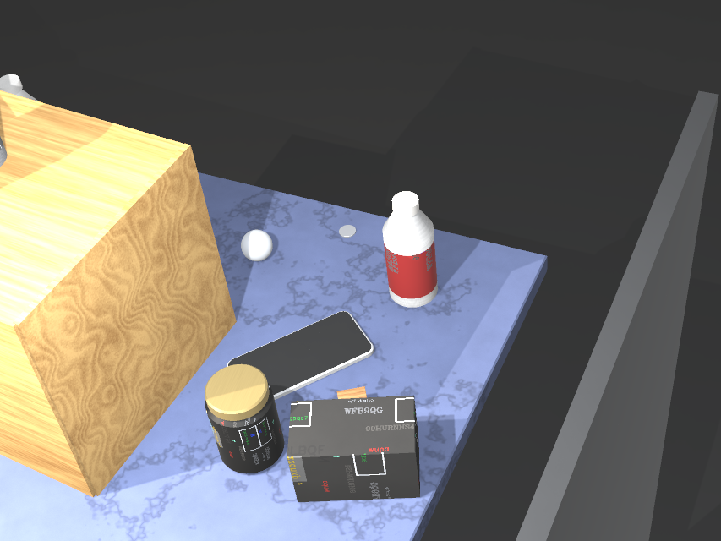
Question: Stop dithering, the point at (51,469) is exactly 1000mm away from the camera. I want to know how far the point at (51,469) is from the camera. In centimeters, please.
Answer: It's 100 cm, as stated.

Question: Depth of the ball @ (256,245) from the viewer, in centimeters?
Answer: That's 116.3 cm.

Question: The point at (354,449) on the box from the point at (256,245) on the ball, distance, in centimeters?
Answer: Straight line: 31.2 cm.

